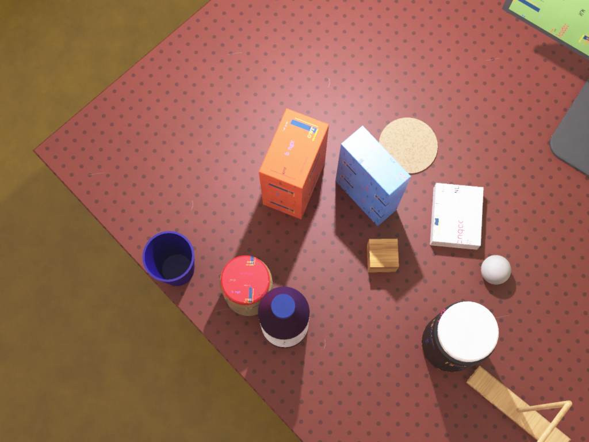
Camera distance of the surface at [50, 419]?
The depth is 198.6 cm.
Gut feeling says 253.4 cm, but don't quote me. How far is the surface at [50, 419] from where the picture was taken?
Somewhere near 198.6 cm.
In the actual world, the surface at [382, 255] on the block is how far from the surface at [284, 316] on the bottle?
Close to 22.7 cm.
